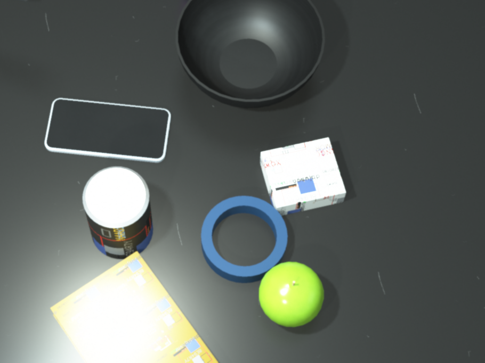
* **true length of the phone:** 0.15 m
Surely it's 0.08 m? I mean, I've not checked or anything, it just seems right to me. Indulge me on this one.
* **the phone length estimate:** 0.15 m
